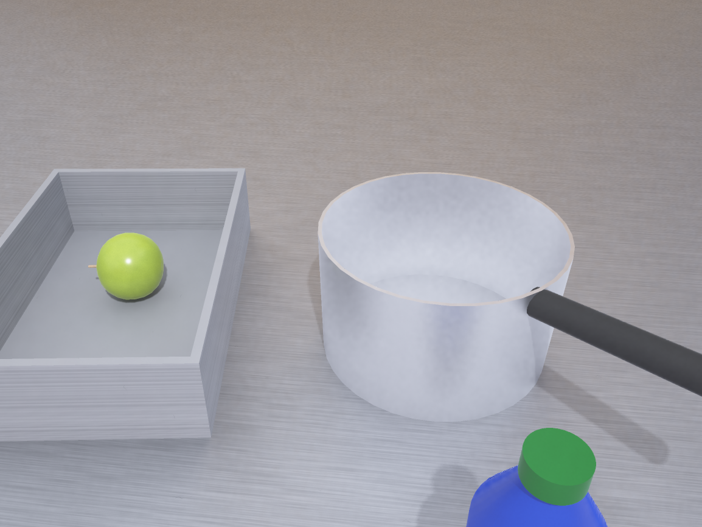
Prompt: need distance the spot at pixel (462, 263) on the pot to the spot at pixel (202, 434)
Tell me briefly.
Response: Just about 11.7 inches.

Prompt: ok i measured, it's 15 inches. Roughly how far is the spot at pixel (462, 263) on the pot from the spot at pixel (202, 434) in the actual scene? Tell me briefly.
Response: 15 inches

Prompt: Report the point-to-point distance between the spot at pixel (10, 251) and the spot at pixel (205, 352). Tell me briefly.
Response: It comes to 11.9 inches.

